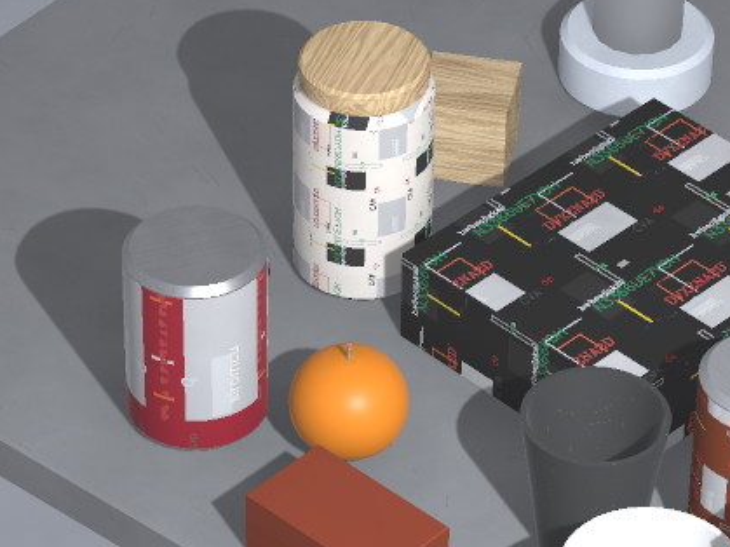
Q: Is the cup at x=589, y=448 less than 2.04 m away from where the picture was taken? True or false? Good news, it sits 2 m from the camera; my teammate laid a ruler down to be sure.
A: true
